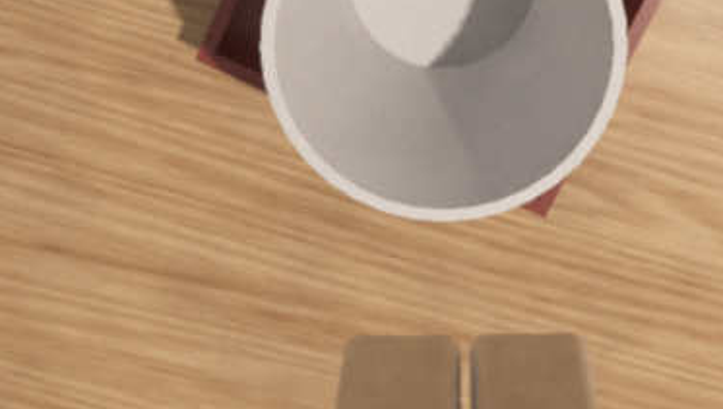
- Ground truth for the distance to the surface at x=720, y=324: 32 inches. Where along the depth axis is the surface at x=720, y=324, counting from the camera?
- You said it's 32 inches.
